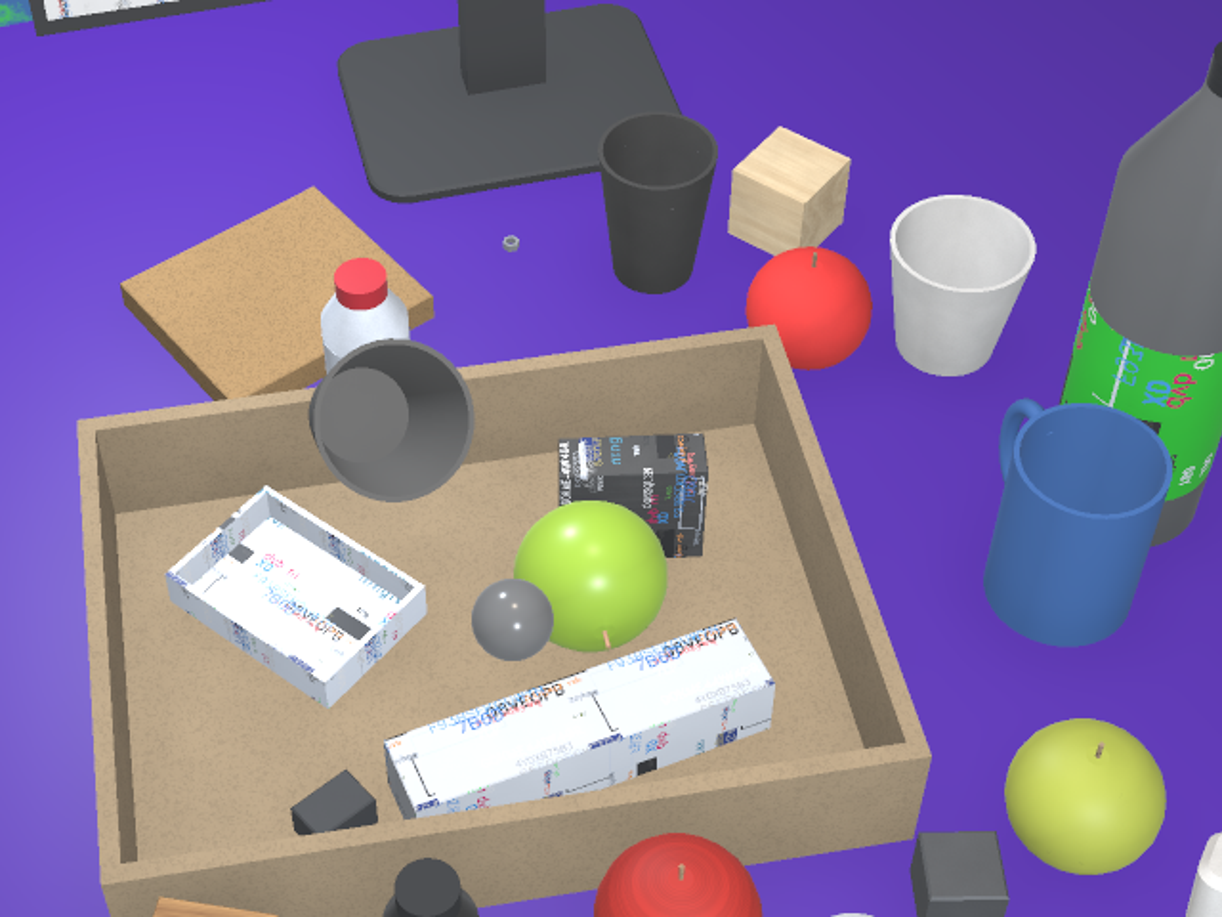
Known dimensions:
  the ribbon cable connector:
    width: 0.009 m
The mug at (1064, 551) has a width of 0.078 m.
